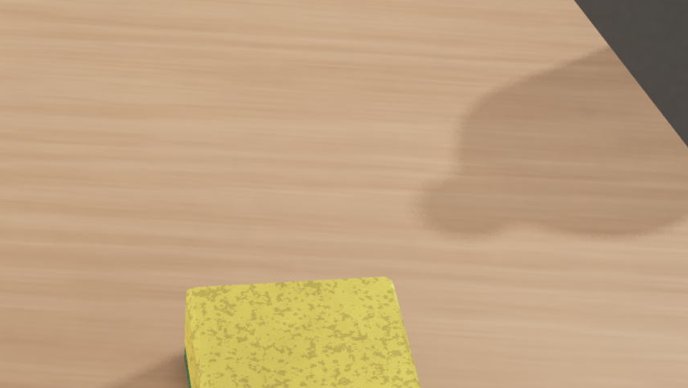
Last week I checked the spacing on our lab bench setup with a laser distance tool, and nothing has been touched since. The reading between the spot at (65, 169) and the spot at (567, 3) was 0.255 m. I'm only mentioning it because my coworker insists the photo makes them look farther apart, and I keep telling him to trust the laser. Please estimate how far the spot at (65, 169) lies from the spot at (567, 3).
According to the information above, 0.255 m.
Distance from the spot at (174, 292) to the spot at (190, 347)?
It comes to 0.058 m.
